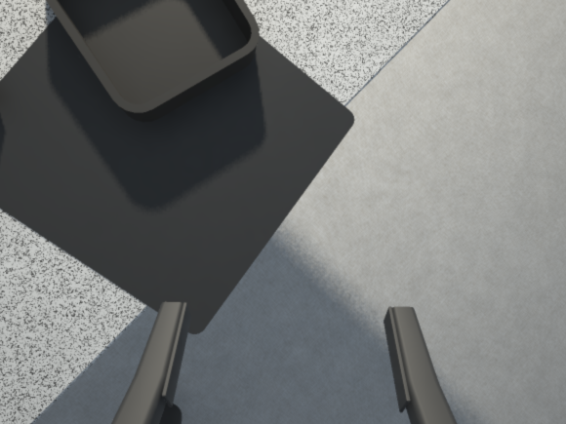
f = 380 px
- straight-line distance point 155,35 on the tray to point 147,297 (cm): 23
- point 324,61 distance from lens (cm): 37
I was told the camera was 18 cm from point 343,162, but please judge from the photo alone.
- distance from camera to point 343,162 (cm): 116
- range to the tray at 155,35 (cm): 34
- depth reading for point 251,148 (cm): 36
